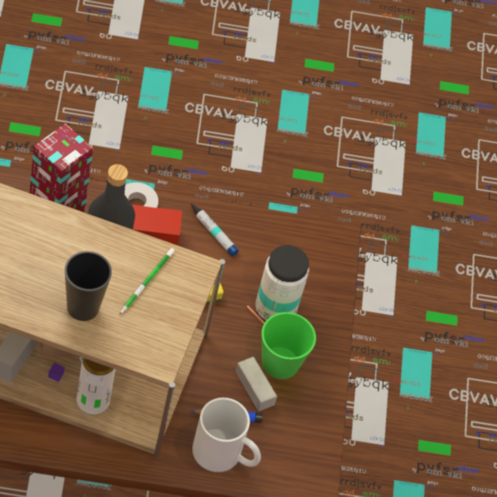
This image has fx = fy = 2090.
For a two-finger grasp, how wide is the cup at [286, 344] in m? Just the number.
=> 0.09
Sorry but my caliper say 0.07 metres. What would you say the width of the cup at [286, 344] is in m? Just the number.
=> 0.07
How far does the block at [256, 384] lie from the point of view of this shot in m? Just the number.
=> 2.63
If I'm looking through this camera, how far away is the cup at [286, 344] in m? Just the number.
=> 2.69
